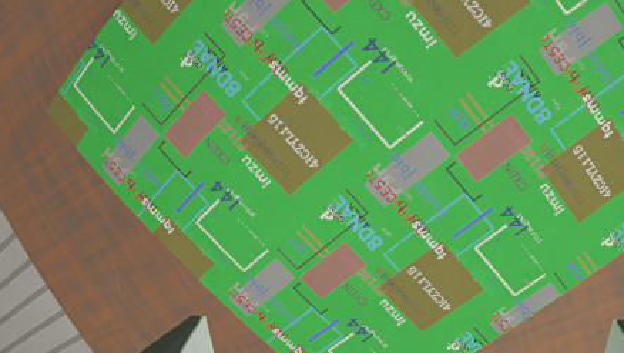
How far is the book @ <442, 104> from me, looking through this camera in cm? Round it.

13 cm.

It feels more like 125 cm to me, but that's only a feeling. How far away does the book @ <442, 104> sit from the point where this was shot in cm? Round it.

13 cm.

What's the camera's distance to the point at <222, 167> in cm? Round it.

15 cm.

